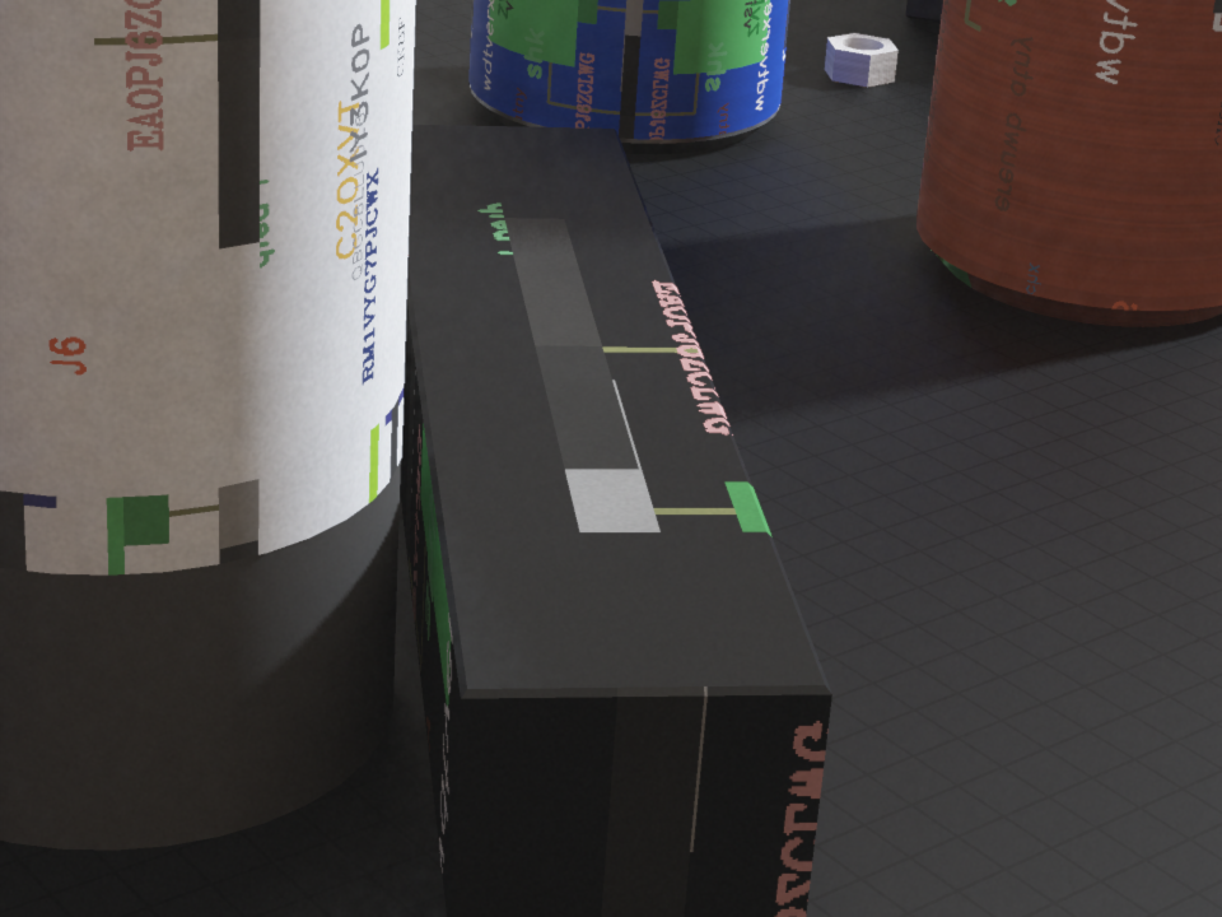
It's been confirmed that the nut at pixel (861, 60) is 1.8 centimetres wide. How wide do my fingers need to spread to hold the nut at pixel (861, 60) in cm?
1.8

